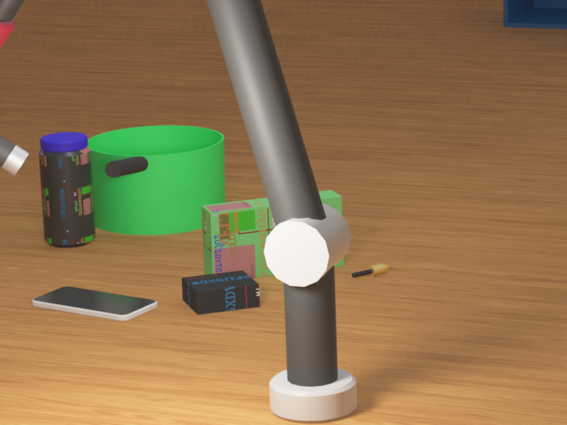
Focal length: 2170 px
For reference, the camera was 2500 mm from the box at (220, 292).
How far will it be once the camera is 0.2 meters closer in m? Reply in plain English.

Going by the figure you gave, it's 2.3 meters.

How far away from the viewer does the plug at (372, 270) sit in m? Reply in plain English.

The plug at (372, 270) sits 2.62 meters from the camera.

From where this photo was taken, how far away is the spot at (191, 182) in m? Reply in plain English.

The spot at (191, 182) is at a depth of 2.85 meters.

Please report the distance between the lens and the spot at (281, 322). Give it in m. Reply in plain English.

Relative to the camera, the spot at (281, 322) sits at a depth of 2.46 meters.

